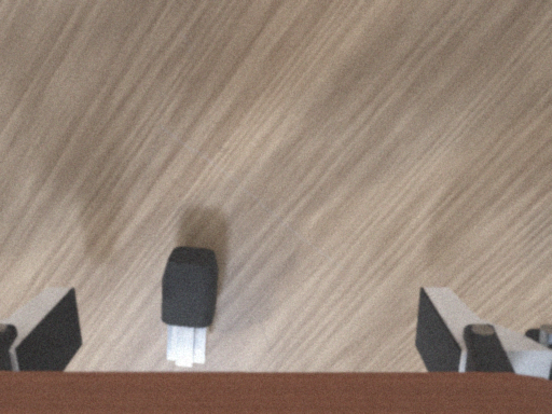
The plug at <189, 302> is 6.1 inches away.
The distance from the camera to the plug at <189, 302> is 6.1 inches.
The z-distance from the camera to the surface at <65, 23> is 5.6 inches.
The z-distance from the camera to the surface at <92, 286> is 6.8 inches.
